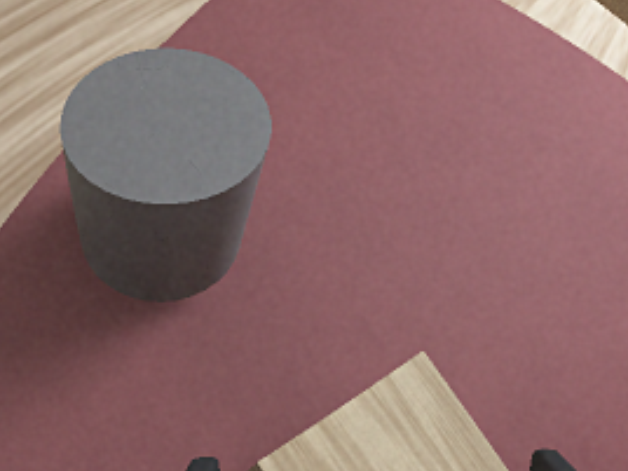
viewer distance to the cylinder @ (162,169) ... 100 millimeters.
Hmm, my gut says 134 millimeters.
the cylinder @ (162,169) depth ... 100 millimeters.
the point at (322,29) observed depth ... 200 millimeters.
